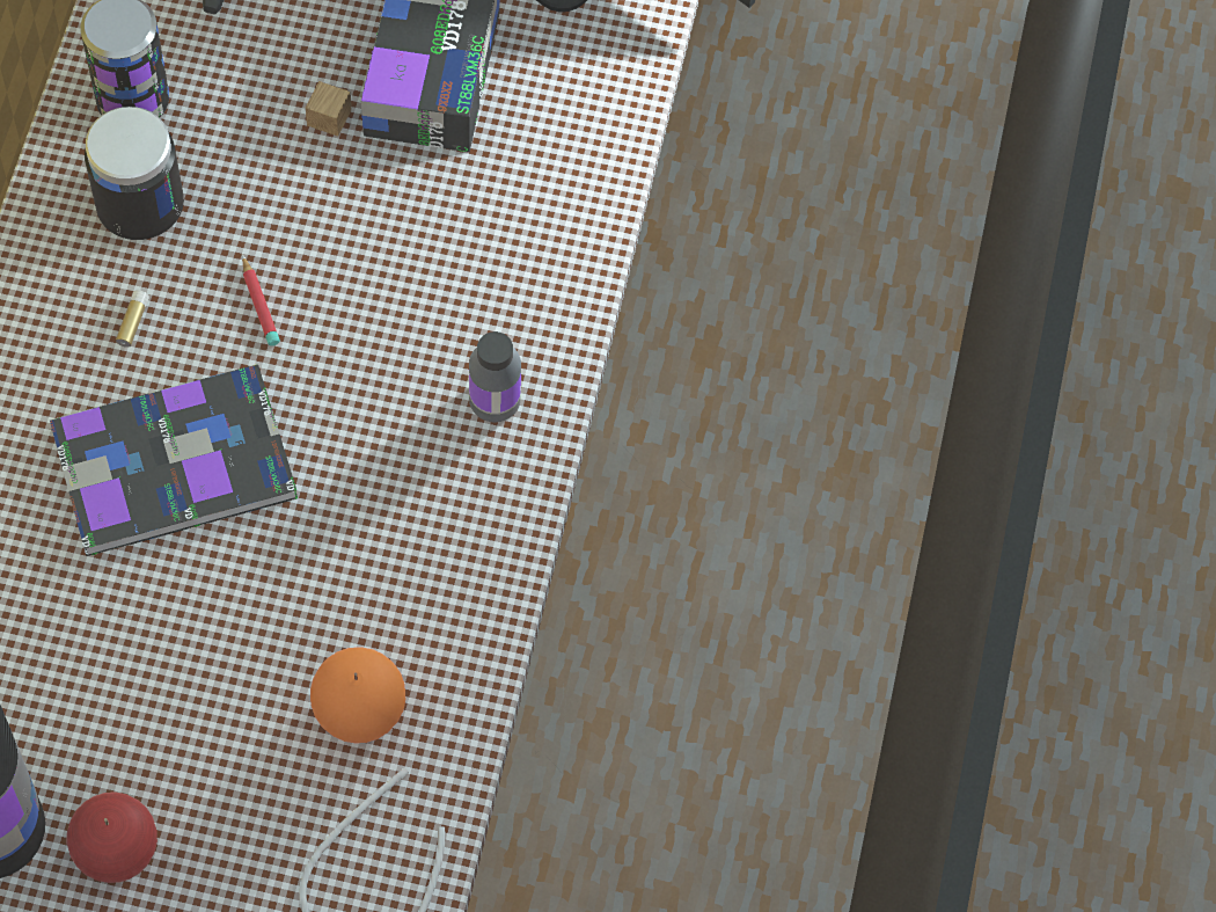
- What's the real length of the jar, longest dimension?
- 0.12 m
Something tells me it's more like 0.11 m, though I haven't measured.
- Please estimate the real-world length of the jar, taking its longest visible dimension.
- 0.12 m
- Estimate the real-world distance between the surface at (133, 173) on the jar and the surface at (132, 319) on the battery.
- 0.13 m
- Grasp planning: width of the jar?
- 0.08 m
